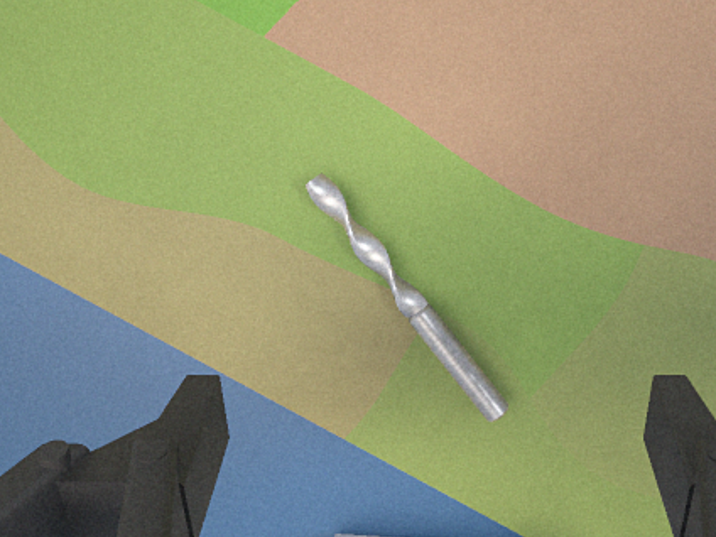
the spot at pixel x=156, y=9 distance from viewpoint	8.2 in.
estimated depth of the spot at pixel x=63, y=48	8.5 in.
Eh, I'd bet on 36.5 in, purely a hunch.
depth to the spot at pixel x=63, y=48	8.5 in.
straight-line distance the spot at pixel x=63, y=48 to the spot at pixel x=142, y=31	0.8 in.
